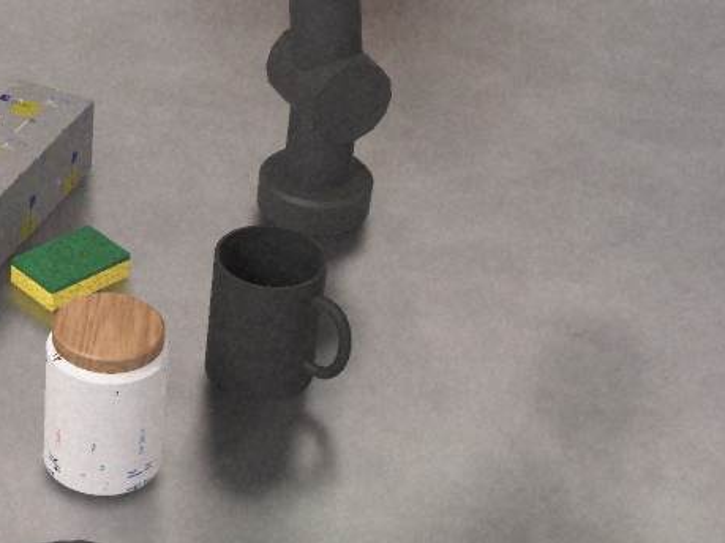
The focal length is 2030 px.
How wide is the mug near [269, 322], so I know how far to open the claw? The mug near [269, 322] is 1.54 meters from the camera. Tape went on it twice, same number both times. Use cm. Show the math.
Distance = 154.0 cm, as given
Edges: (211, 308), (347, 320)
Span in pixels = √((347 − 211)² + (320 − 308)²) = 137 px
Physical span = distance × span in pixels ÷ focal length = 154.0 × 137 ÷ 2030 = 10.4 cm
